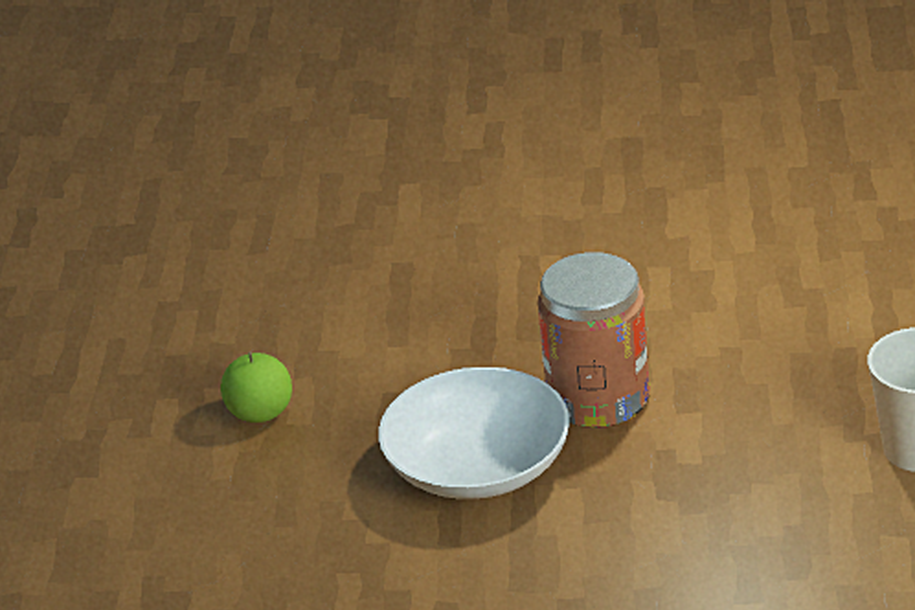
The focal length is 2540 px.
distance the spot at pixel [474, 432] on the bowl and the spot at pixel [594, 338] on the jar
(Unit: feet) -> Around 0.5 feet
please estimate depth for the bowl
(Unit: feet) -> Around 7.1 feet
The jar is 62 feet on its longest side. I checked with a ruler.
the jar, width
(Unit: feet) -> Around 0.3 feet
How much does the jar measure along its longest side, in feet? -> Roughly 0.5 feet. The 62 feet figure must have the wrong number or unit.
